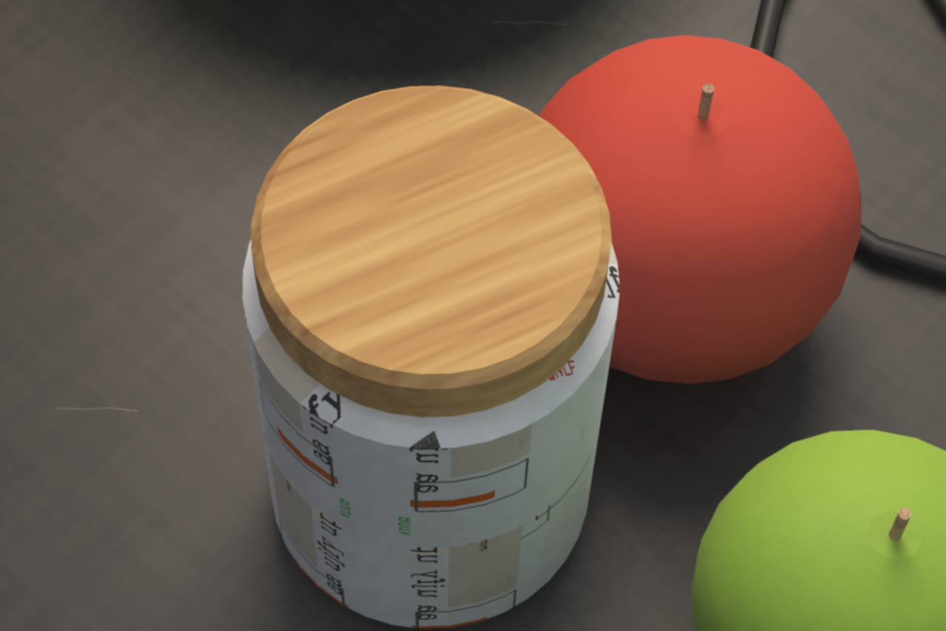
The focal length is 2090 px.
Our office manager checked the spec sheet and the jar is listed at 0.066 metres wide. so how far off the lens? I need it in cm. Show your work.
Physical size ≈ 6.6 cm (from the question)
Edges: (255, 382), (614, 329)
Size in the image = √((614 - 255)² + (382 - 329)²) = 363 px
Depth = focal length × physical size / size in the image = 2090 × 6.6 / 363 = 38.0 cm
